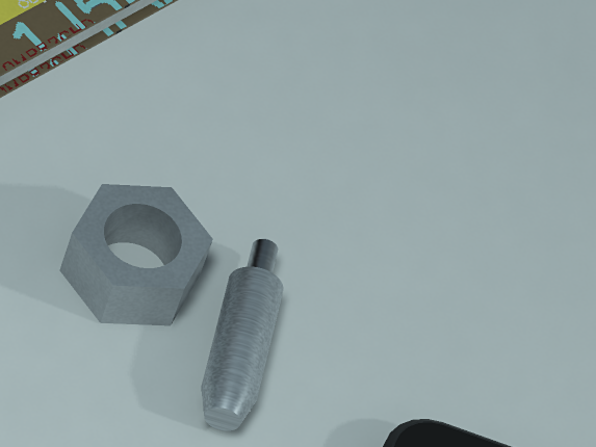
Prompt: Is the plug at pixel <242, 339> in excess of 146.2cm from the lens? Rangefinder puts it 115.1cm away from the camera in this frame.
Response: no

